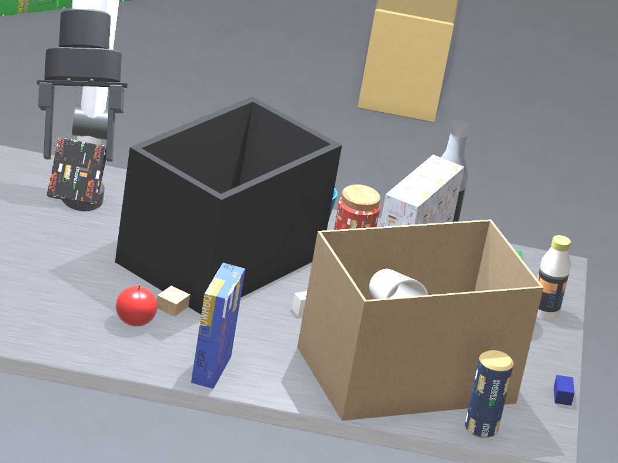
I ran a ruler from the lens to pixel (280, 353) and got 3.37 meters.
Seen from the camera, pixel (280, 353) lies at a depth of 3.37 meters.
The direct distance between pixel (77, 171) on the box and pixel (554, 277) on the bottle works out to 0.77 meters.
